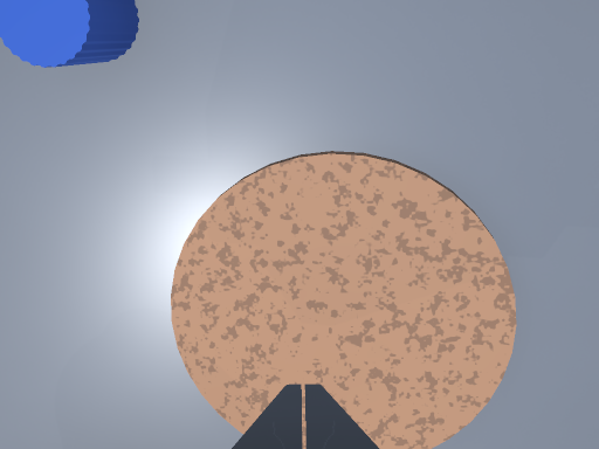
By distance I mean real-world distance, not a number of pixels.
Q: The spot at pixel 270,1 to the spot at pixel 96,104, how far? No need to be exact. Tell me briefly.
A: roughly 2 inches
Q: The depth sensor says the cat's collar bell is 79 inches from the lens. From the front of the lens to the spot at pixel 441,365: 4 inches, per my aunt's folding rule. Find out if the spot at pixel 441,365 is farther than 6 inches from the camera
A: no
